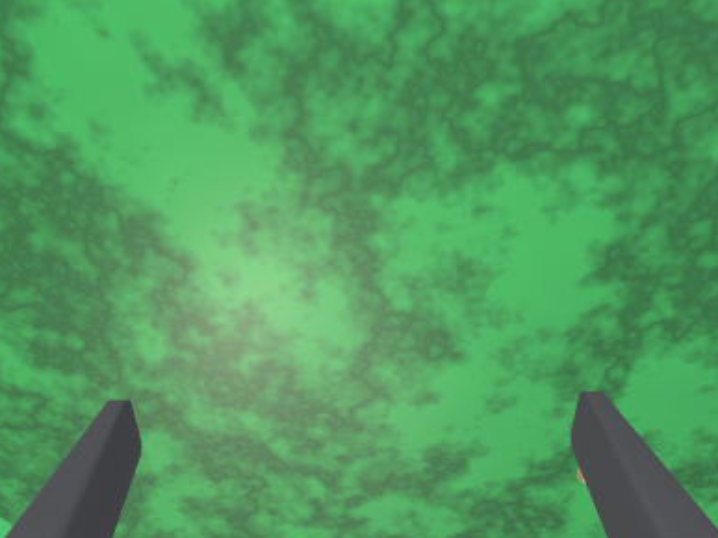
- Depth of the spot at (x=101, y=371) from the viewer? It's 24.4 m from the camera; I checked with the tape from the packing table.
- It looks closer to 24.4 cm, so I'd double-check that 24.4 m.
